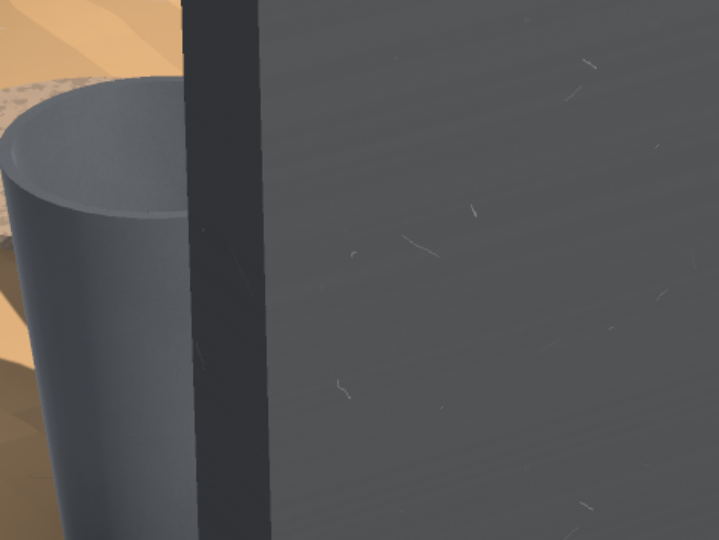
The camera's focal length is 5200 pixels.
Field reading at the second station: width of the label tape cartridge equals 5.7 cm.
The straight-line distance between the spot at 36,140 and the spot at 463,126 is 49.9 cm.
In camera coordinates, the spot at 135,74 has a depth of 140.7 cm.
